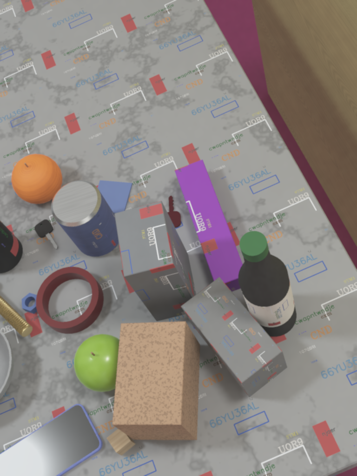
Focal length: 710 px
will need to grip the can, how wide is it 7.3 cm
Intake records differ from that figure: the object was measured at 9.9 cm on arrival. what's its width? 9.9 cm
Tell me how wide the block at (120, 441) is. 3.3 cm
